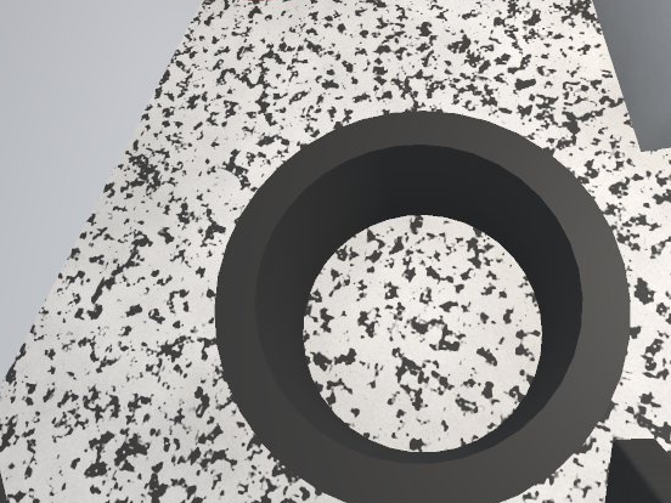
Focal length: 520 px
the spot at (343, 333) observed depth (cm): 16.9
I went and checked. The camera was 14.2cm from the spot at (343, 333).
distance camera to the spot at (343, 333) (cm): 14.2
